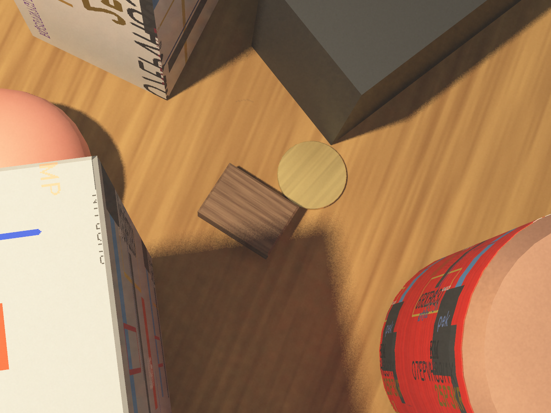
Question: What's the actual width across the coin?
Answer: 0.025 m

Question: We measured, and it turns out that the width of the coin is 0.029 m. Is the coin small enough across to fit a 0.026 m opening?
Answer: no

